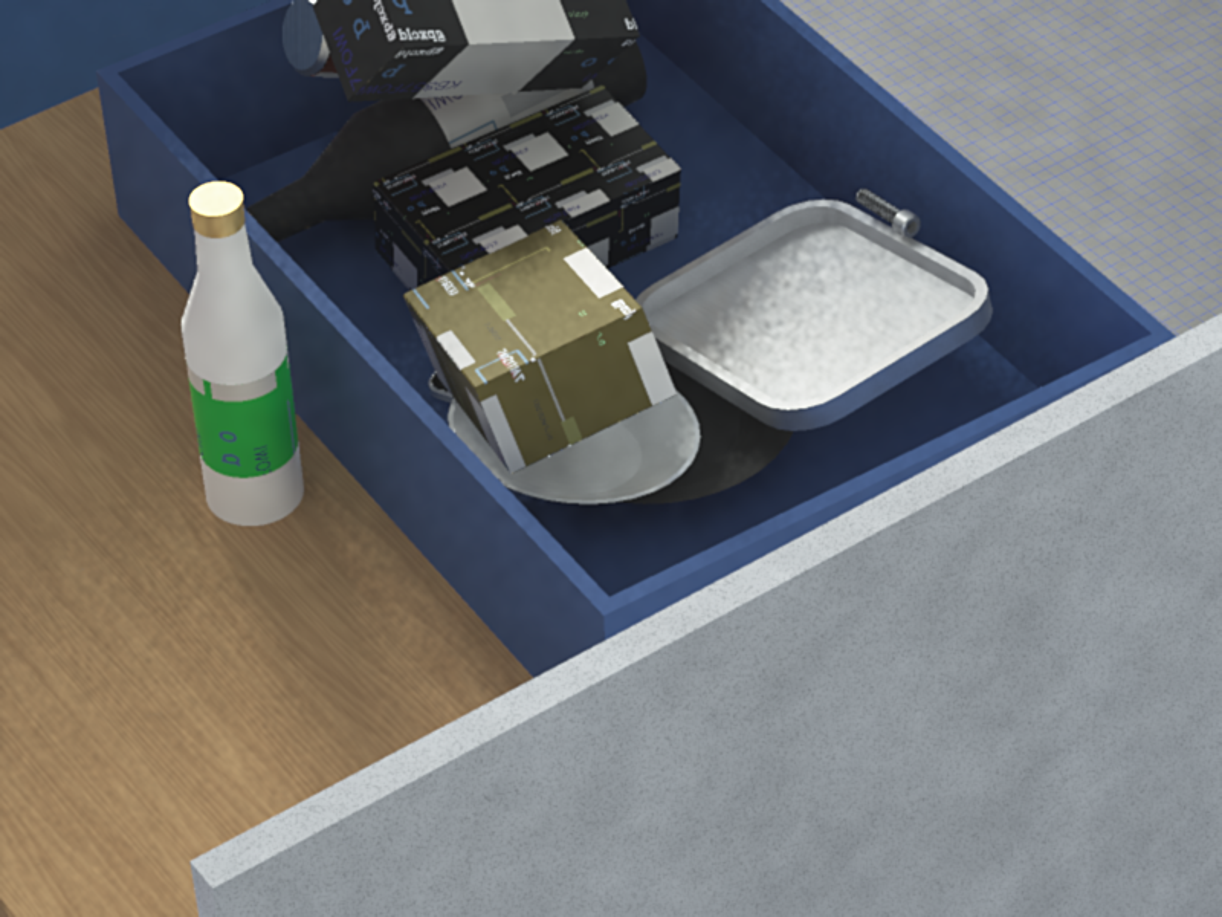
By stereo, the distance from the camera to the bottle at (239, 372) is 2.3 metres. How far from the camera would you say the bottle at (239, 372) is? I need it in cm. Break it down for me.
Depth ≈ 230.0 cm (given)
No estimate is needed, so the answer is 230.0 cm.
